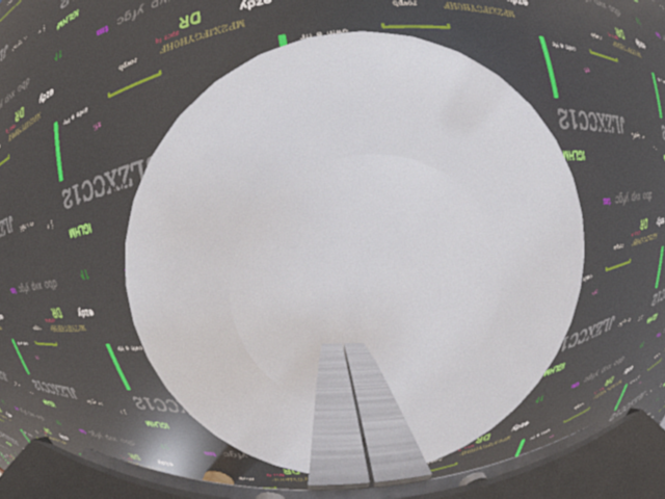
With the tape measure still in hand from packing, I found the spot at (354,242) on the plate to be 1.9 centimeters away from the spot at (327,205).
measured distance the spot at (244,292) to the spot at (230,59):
10.4 centimeters.
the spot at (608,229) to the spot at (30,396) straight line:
48.1 centimeters.
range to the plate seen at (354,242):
12.3 centimeters.
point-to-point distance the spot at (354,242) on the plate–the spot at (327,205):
1.9 centimeters.
